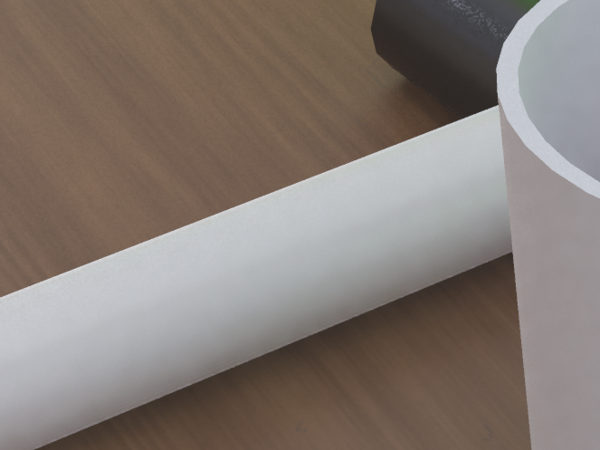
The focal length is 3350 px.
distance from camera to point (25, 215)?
606 millimeters.
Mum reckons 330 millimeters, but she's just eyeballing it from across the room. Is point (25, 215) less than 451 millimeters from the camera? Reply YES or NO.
NO.
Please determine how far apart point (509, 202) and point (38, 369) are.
I'd say 98 millimeters.
